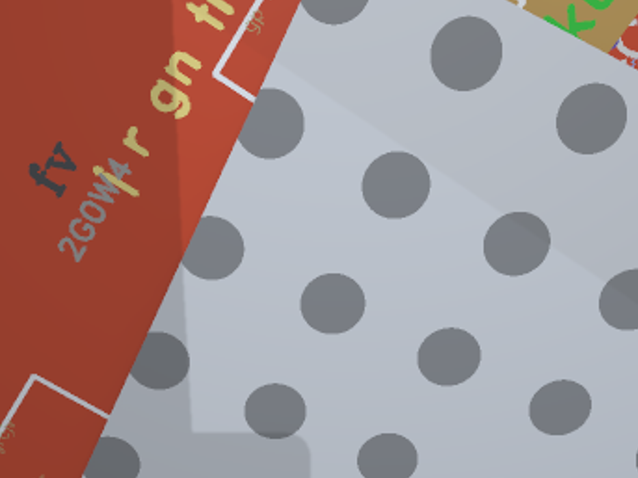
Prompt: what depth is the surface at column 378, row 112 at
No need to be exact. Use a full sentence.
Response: The surface at column 378, row 112 sits 24 centimetres from the camera.

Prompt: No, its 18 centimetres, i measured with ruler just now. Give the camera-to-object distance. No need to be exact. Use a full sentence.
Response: Along the camera's viewing axis, the surface at column 378, row 112 is 18 centimetres out.

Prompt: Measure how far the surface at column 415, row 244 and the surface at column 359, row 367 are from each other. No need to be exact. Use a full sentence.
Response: In the real scene, the surface at column 415, row 244 and the surface at column 359, row 367 are separated by 3 centimetres, point to point.

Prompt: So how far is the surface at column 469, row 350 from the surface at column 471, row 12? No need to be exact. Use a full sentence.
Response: The Euclidean distance from the surface at column 469, row 350 to the surface at column 471, row 12 measures 8 centimetres.

